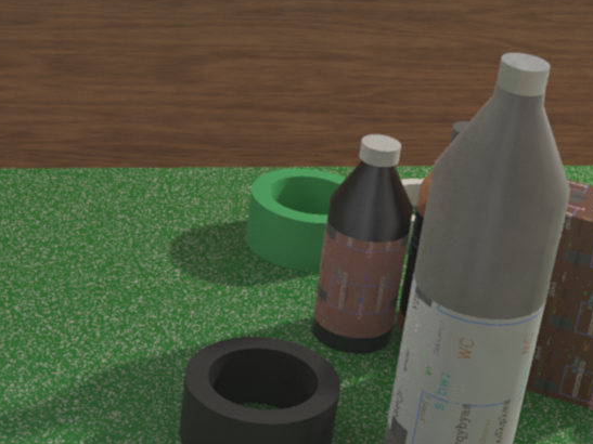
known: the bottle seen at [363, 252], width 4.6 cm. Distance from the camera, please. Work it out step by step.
Actual size ≈ 4.6 cm (your figure)
Edge pixels: (325, 238), (405, 250)
Size in pixels = √((405 - 325)² + (250 - 238)²) = 81 px
Focal length ≈ 1350 px
Depth = focal length · actual size / size in pixels = 1350 · 4.6 / 81 = 76.7 cm
